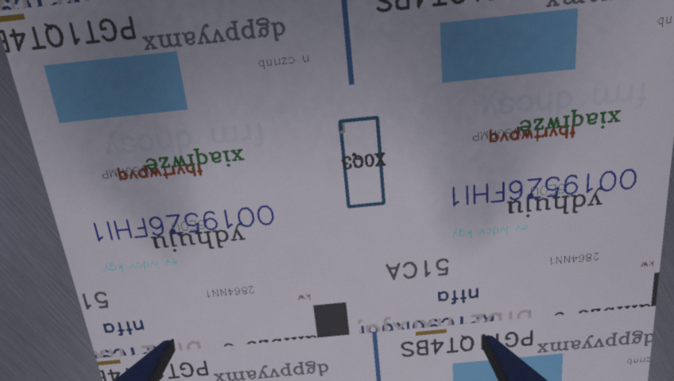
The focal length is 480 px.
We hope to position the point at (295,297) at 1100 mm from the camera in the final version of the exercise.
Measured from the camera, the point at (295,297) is 173 mm away.
